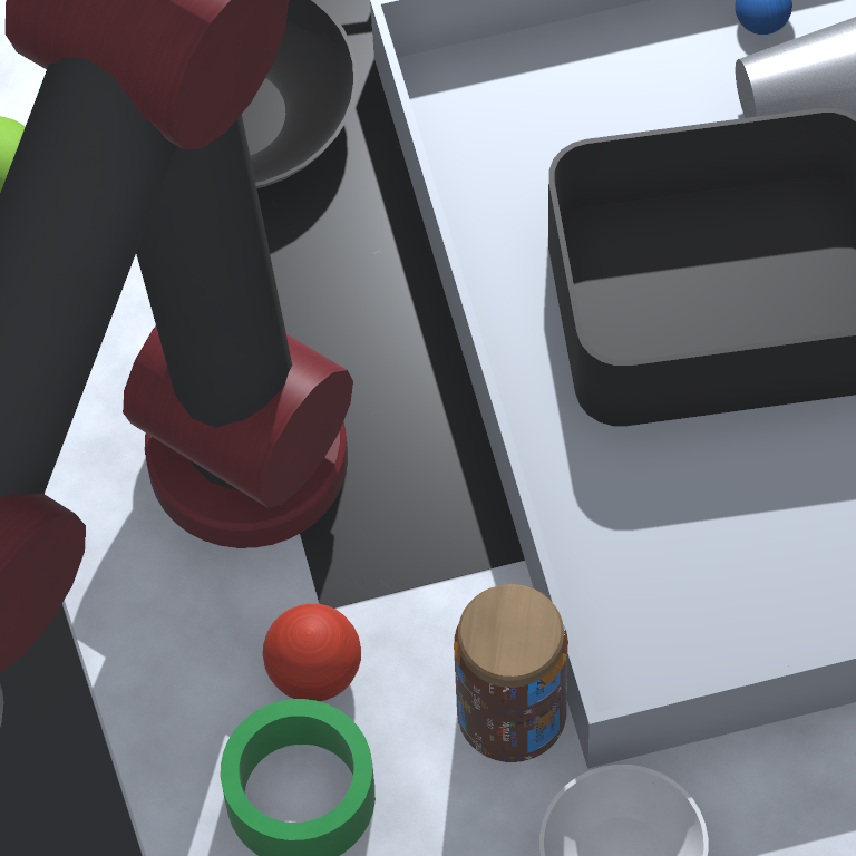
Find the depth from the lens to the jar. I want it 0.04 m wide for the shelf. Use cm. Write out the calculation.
True size ≈ 7.2 cm
Opposite edges: (455, 673), (566, 673)
Size in the image = 566 - 455 = 111 px
Focal length ≈ 3360 px
Depth = focal length × true size / size in the image = 3360 × 7.2 / 111 = 217.9 cm
